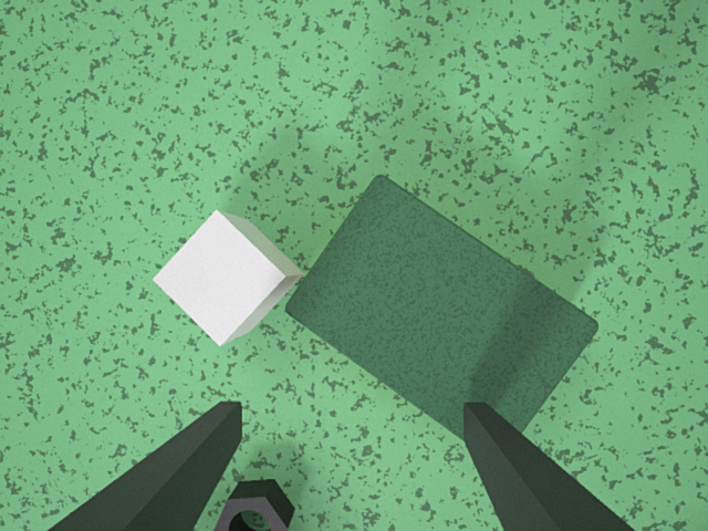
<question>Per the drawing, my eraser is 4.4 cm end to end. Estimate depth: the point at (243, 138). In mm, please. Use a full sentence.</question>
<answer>Relative to the camera, the point at (243, 138) sits at a depth of 171mm.</answer>
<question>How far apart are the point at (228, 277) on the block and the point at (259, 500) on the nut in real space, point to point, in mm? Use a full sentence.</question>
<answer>Measured point to point, the point at (228, 277) on the block and the point at (259, 500) on the nut are 87mm apart.</answer>
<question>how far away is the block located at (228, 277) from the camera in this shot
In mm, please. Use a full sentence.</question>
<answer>The camera is separated from the block located at (228, 277) by 138mm.</answer>
